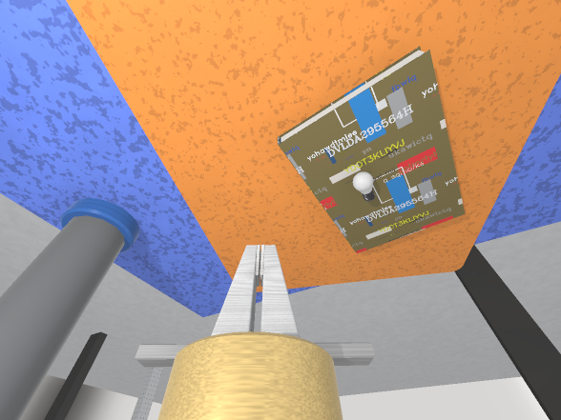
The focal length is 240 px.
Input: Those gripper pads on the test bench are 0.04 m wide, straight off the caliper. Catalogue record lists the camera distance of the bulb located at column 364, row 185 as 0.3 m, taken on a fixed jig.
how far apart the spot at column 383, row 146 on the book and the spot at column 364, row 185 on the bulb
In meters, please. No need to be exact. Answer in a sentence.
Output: The segment joining the spot at column 383, row 146 on the book and the spot at column 364, row 185 on the bulb has a length of 0.05 m.
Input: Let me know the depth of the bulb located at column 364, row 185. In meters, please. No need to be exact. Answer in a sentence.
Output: The bulb located at column 364, row 185 is at a depth of 0.3 m.
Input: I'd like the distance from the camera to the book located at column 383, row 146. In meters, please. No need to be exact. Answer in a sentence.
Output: Seen from the camera, the book located at column 383, row 146 lies at a depth of 0.29 m.
